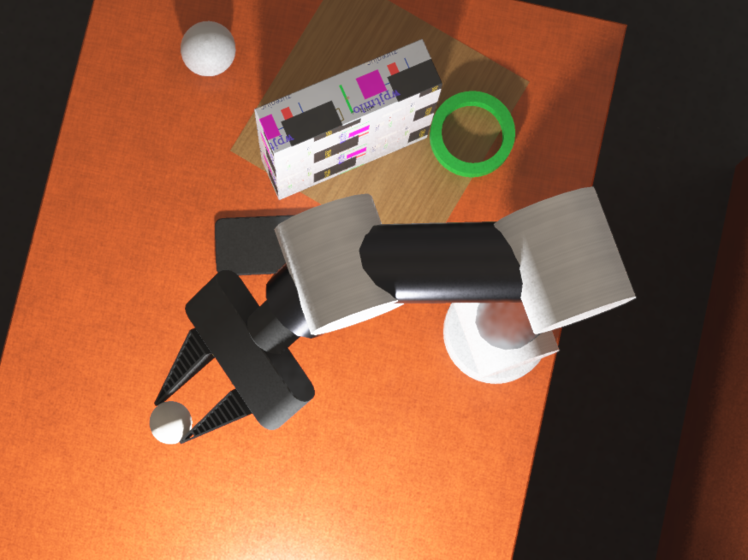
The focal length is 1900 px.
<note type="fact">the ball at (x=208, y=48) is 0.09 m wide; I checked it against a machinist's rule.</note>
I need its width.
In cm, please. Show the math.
Real size = 9.0 cm (given)
There's nothing to calculate: the width is 9.0 cm.
